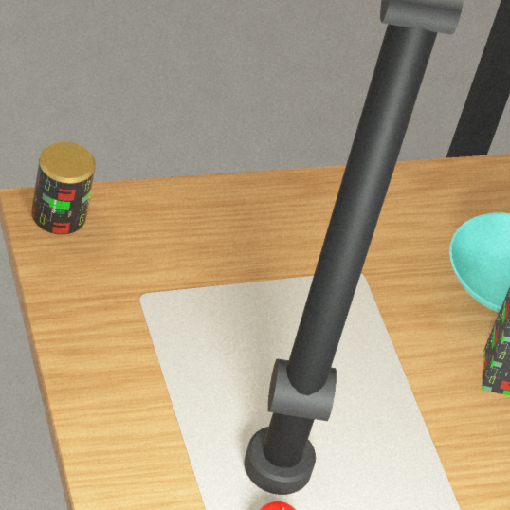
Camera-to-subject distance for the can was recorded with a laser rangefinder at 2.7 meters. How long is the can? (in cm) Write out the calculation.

Distance from the camera ≈ 270.0 cm (given)
Opposite edges: (56, 234), (70, 142)
Size in pixels = √((70 - 56)² + (234 - 142)²) = 93 px
Focal length ≈ 2080 px
Physical size = distance from the camera · size in pixels / focal length = 270.0 · 93 / 2080 = 12.1 cm
